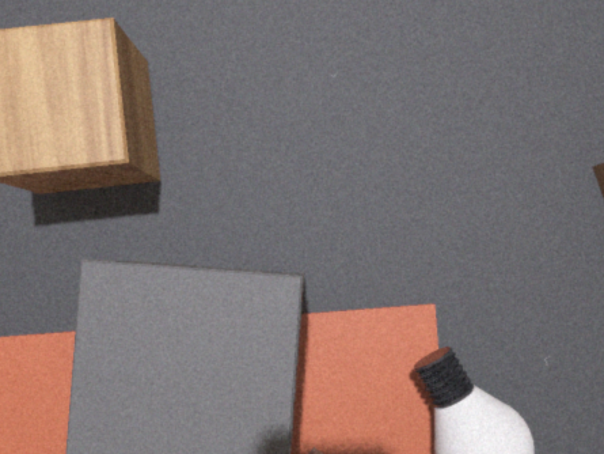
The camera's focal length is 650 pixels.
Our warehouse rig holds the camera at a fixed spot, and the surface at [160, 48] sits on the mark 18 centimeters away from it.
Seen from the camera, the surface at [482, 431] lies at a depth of 14.9 centimeters.
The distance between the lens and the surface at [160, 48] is 18 centimeters.
